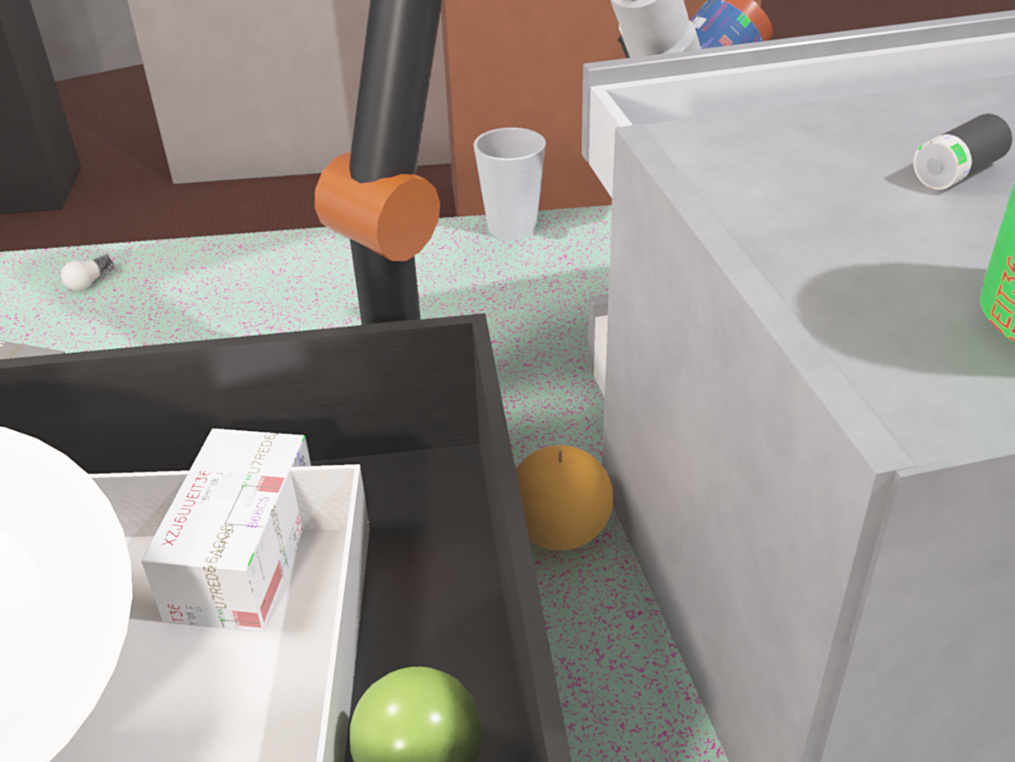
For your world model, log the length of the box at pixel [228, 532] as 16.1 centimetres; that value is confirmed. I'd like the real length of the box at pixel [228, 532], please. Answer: 16.1 centimetres
